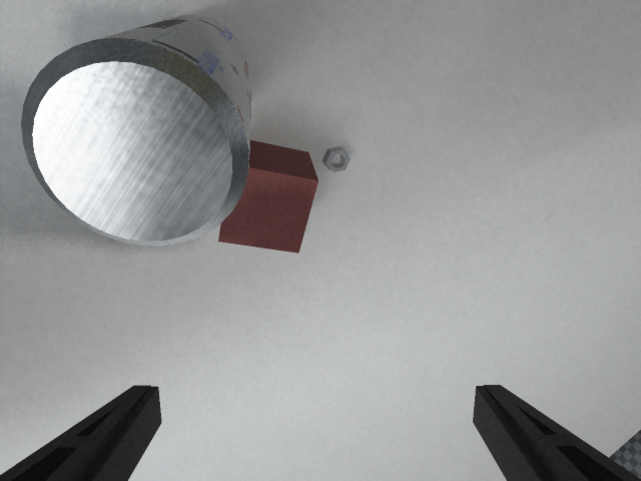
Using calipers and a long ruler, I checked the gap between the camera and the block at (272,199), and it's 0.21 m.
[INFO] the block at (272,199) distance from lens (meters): 0.21
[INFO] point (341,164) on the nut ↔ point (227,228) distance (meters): 0.082
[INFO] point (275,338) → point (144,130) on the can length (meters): 0.249
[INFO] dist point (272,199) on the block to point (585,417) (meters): 0.455
